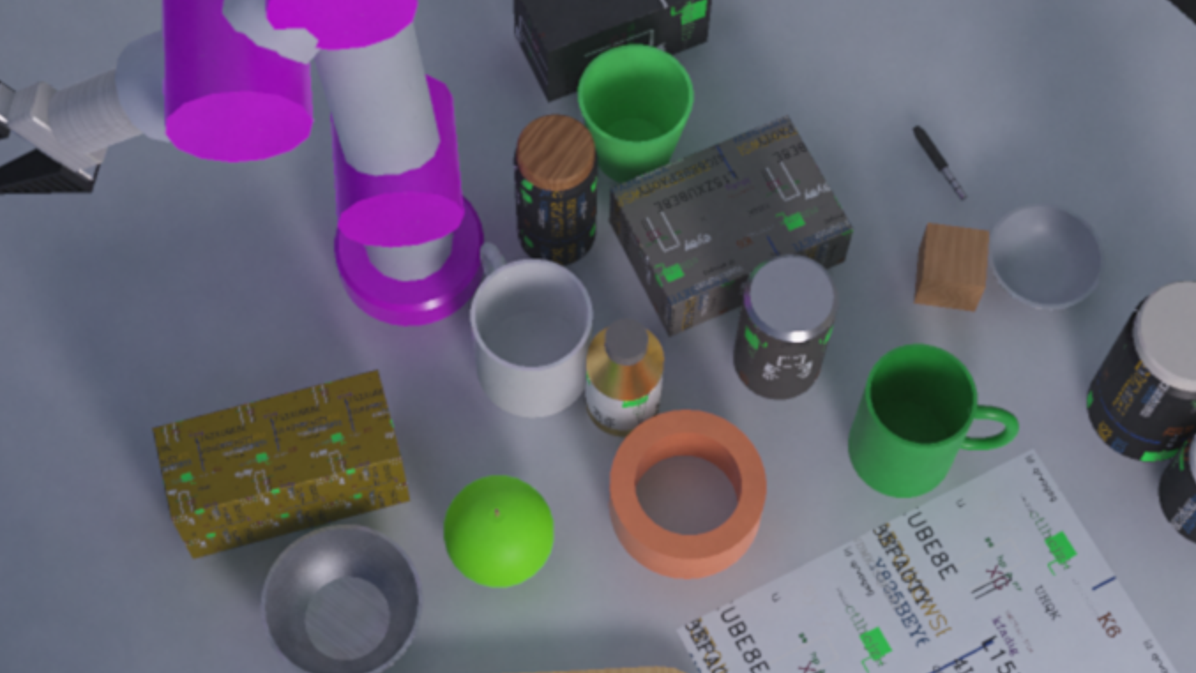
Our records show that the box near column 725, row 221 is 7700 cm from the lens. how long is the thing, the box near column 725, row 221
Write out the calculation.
7700 cm can't be right, so I'll go by the picture.
Distance ~ 159.1 cm
Edges: (632, 265), (825, 182)
Size in the image = sqrt((825 - 632)**2 + (265 - 182)**2) = 210 px
Focal length ~ 2130 px
Actual size = distance * size in the image / focal length = 159.1 * 210 / 2130 = 15.7 cm
